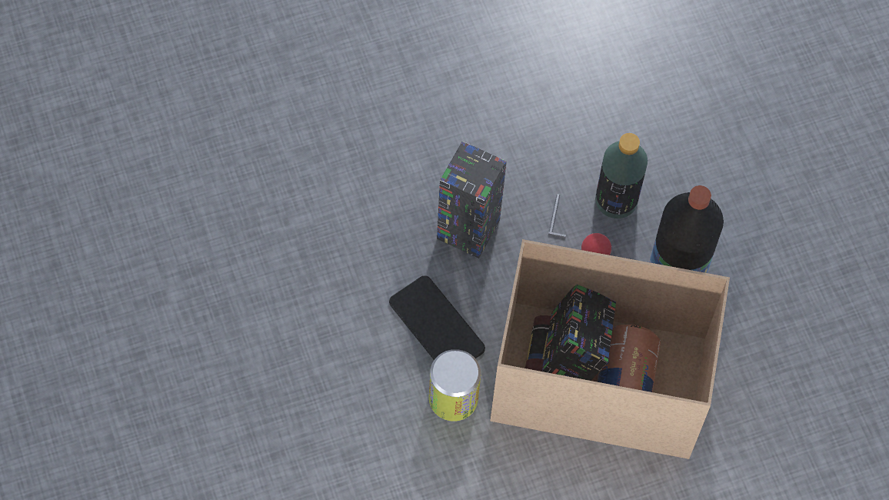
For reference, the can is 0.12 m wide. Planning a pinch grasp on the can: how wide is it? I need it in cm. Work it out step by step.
Real size ≈ 12.0 cm (as stated)
Answer: 12.0 cm
